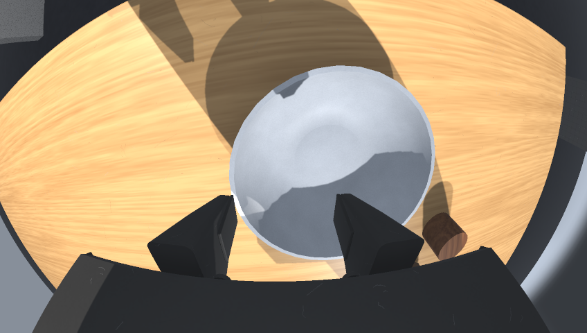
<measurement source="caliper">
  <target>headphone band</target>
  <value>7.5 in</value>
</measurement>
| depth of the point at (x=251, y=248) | 8.1 in |
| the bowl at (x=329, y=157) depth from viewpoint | 6.5 in |
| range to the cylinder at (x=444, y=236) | 7.1 in |
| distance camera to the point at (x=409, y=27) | 5.1 in |
